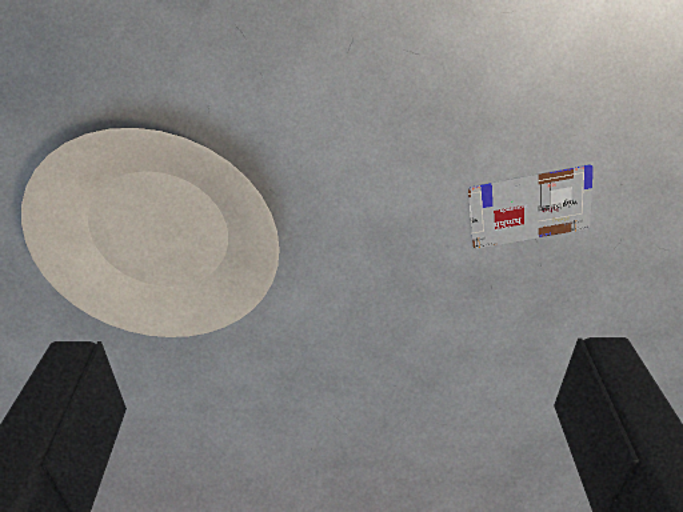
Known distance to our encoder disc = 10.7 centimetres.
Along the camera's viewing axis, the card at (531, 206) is 41.2 centimetres out.
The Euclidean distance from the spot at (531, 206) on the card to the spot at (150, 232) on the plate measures 27.5 centimetres.
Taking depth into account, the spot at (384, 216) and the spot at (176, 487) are 38.8 centimetres apart.
